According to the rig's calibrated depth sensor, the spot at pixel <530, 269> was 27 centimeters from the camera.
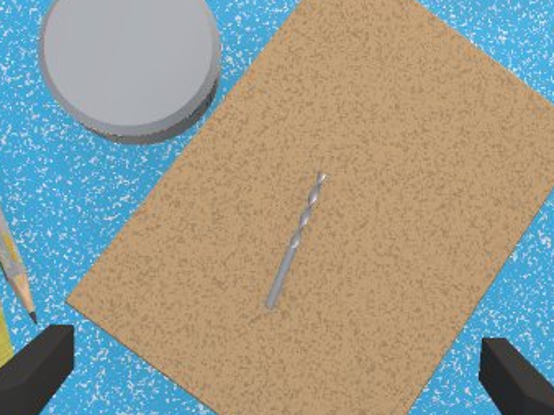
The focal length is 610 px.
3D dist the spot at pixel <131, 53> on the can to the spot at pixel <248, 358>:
12.2 centimeters
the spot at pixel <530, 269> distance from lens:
27 centimeters
